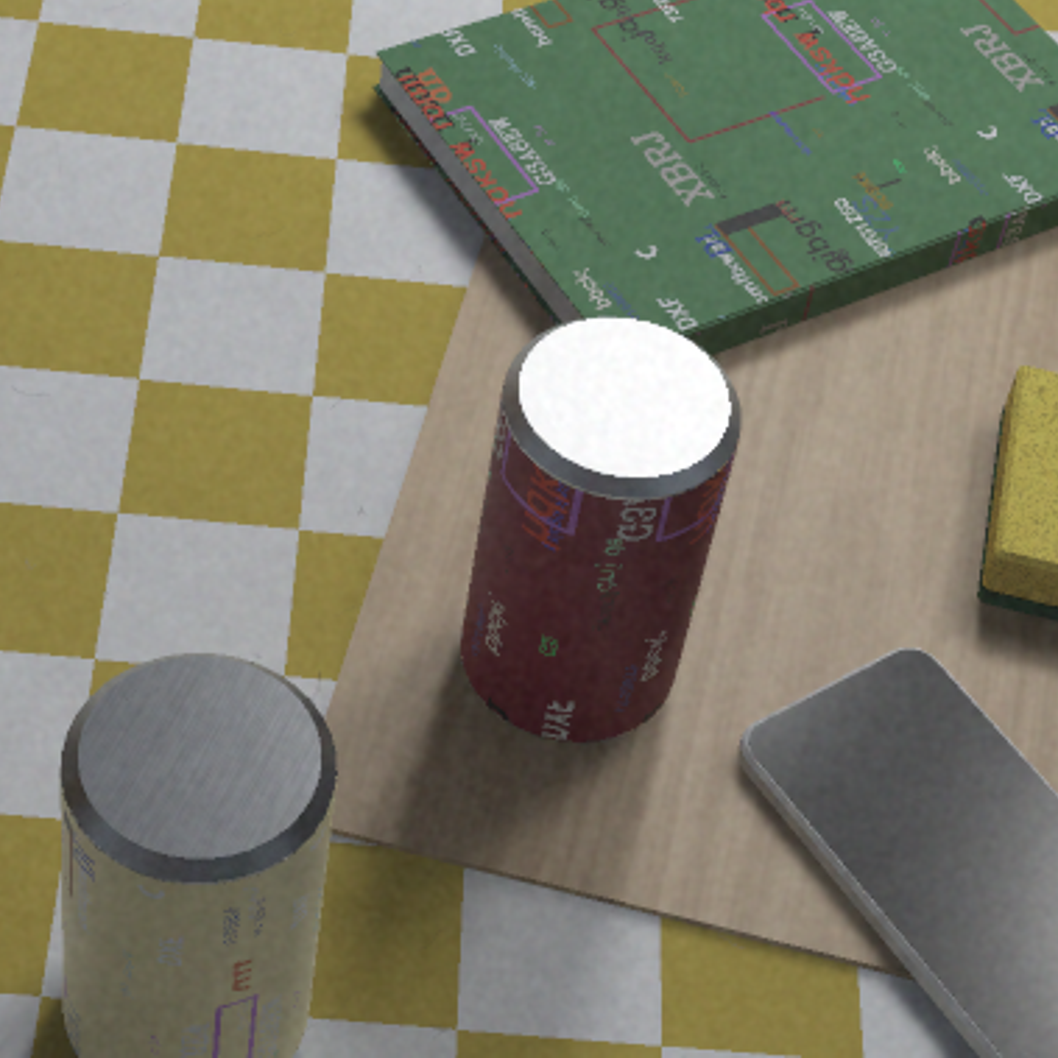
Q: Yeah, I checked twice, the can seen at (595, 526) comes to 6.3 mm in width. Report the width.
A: It looks closer to 6.3 centimetres, so I'd double-check that 6.3 mm.
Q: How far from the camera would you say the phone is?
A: 79.6 centimetres.
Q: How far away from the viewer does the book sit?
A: 98.7 centimetres.
